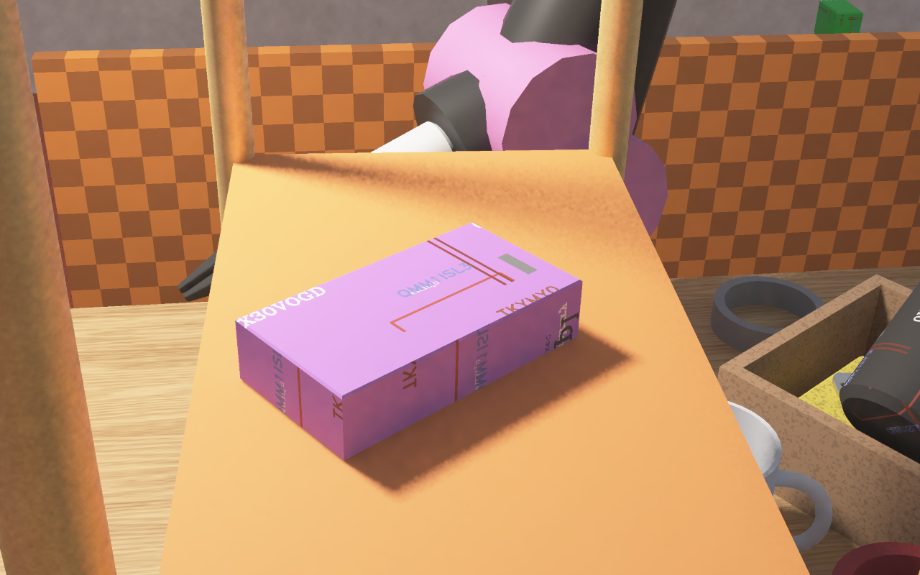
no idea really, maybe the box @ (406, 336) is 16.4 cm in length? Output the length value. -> 12.5 cm
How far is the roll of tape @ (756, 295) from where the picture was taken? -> 101.7 cm
